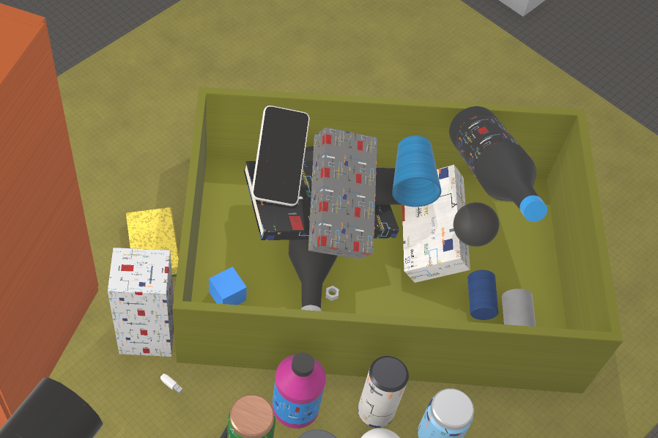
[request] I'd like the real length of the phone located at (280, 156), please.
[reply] 0.5 ft
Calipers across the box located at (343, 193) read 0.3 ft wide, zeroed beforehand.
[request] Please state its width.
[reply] 0.3 ft
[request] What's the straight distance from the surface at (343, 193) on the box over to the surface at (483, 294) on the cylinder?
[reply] 0.9 ft
